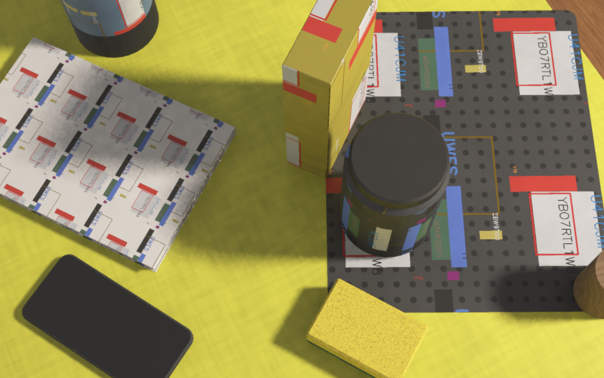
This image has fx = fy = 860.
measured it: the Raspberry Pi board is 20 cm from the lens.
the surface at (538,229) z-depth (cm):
80.2
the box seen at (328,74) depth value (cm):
65.7
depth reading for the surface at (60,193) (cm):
80.6
